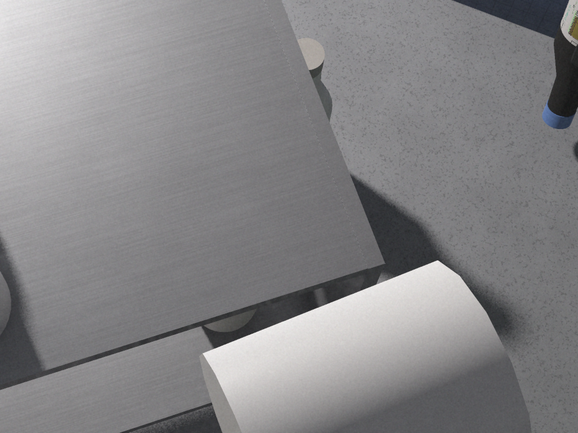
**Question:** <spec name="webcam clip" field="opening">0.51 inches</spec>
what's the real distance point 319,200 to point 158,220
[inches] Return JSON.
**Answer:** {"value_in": 3.6}

